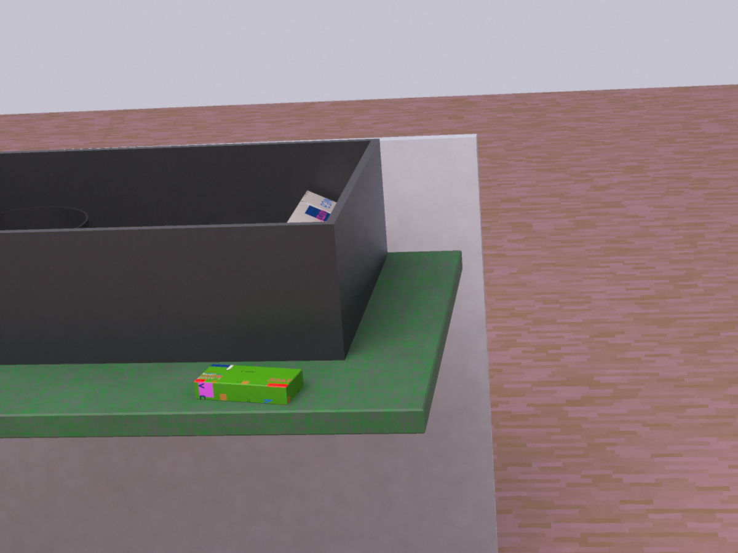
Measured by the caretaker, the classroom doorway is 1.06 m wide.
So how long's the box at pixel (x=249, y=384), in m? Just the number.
0.12
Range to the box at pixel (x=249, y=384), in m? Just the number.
1.82
